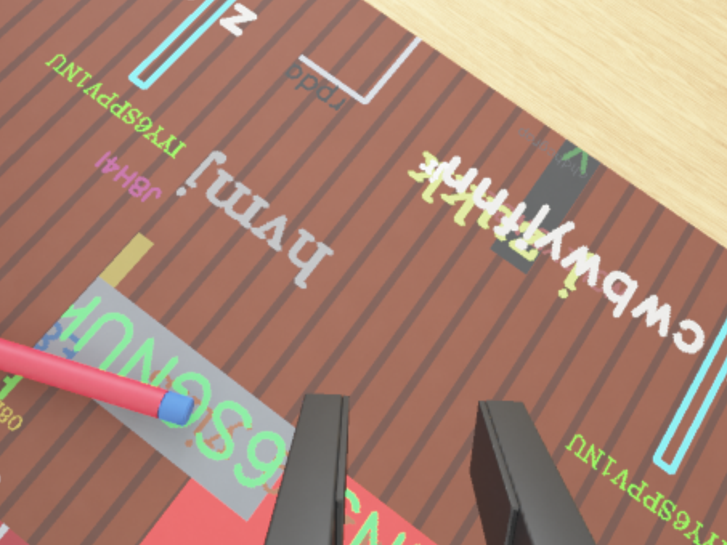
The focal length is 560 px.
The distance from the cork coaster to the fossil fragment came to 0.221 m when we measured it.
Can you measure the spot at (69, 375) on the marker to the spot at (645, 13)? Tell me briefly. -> Straight line: 1.326 m.
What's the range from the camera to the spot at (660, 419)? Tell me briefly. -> Somewhere near 0.278 m.
